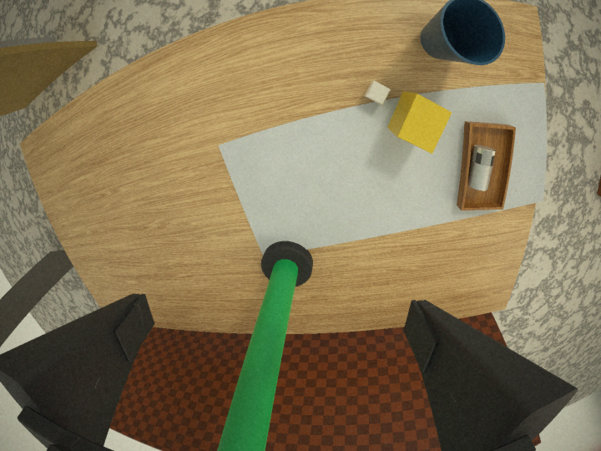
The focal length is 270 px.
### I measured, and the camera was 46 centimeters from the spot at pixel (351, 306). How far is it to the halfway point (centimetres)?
Going by the figure you gave, it's 23 cm.

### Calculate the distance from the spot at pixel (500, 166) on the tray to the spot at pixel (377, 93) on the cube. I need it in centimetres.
Straight line: 20.3 cm.

